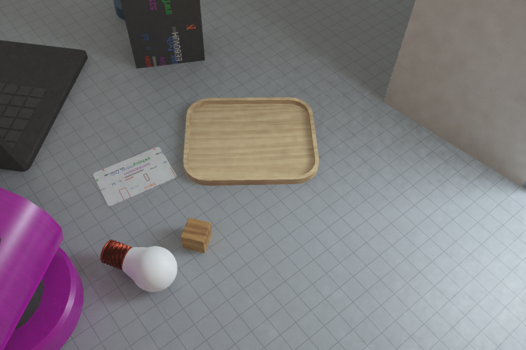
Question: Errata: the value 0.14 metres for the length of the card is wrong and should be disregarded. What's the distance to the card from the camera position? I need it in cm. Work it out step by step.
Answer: Actual size ≈ 8.5 cm
Edge pixels: (101, 190), (167, 160)
Size in the image = sqrt((167 - 101)^2 + (190 - 160)^2) = 72 px
Focal length ≈ 490 px
Depth = focal length * actual size / size in the image = 490 * 8.5 / 72 = 57.8 cm
